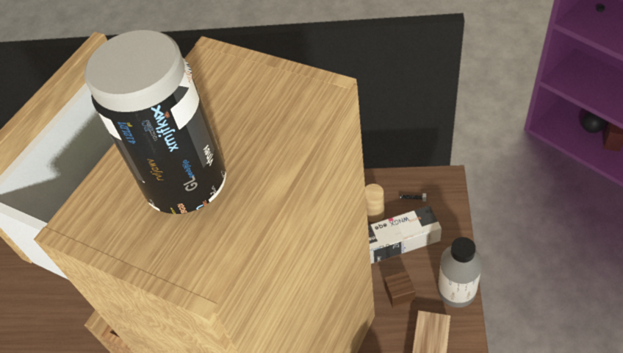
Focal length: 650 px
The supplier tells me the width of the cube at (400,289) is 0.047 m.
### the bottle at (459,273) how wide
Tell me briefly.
0.064 m

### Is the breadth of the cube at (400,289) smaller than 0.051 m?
Yes.

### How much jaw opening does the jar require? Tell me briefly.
0.08 m

